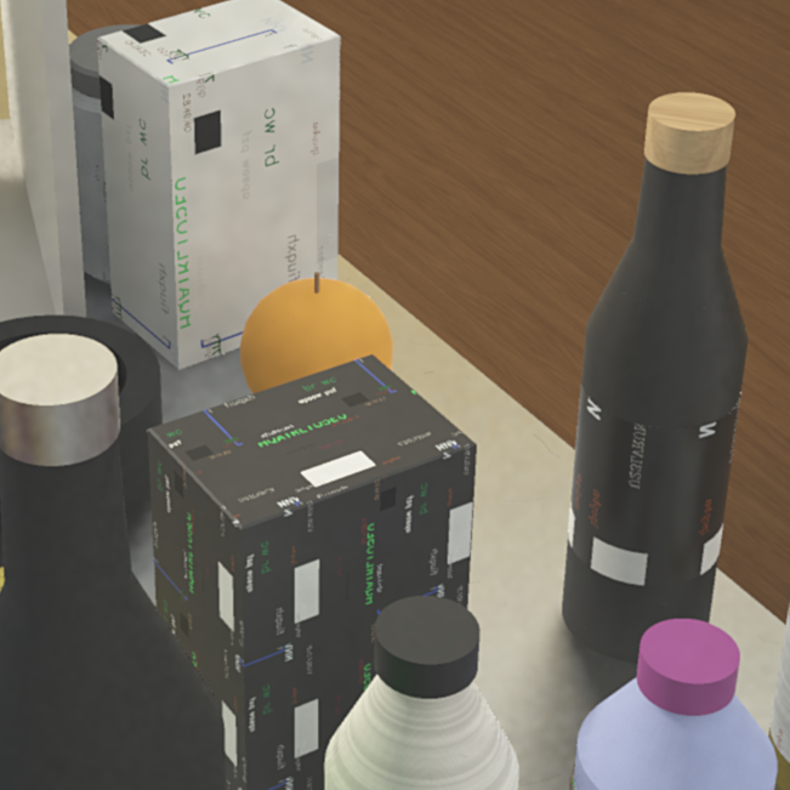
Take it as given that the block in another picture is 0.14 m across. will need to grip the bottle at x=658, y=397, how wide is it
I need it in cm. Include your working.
Depth: about 79.2 cm
Edge pixels: (582, 367), (740, 387)
Apparent size = sqrt((740 - 582)^2 + (387 - 367)^2) = 159 px
Focal length: about 2110 px
Physical size = depth * apparent size / focal length = 79.2 * 159 / 2110 = 6.0 cm
